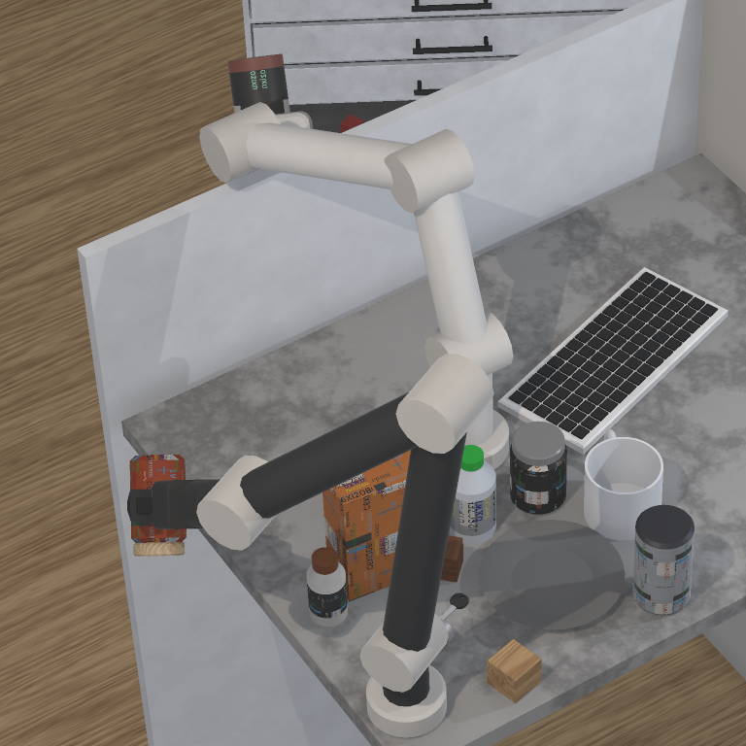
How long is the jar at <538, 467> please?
11 centimeters
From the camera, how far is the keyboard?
369 centimeters
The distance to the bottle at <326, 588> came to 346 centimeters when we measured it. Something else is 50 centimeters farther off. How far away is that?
396 centimeters
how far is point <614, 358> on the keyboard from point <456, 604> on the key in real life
44 centimeters
